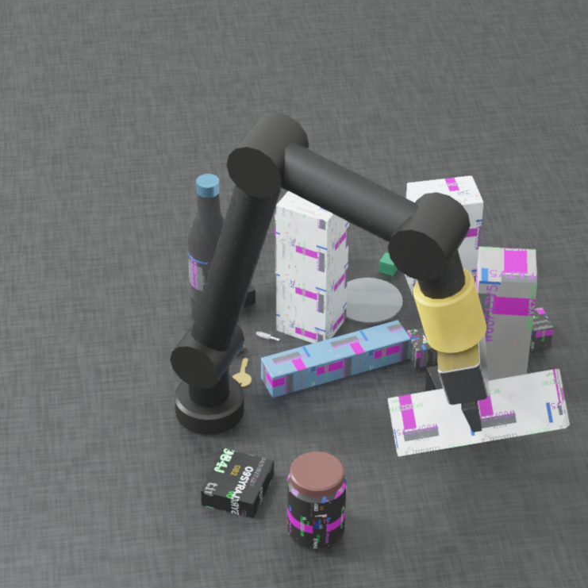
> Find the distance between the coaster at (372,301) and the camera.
Roughly 2.56 m
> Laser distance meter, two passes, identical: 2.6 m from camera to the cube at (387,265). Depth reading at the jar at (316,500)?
Roughly 2.16 m
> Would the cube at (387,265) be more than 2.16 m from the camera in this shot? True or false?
True
